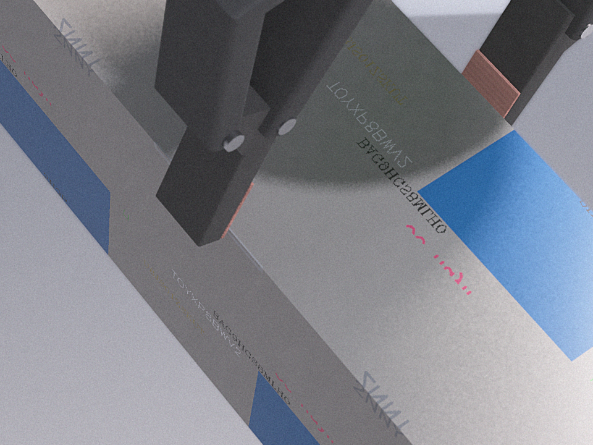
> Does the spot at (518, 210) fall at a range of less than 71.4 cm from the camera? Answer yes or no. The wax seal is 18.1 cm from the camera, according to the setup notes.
Yes
